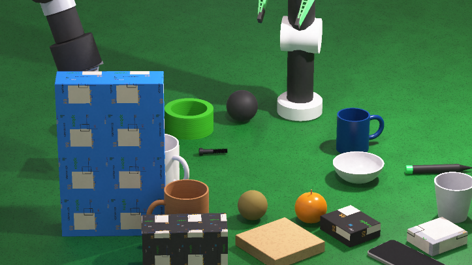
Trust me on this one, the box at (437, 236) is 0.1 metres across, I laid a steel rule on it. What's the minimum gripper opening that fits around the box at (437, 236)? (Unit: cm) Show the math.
True span ≈ 10.0 cm (from the question)
So the width is 10.0 cm.
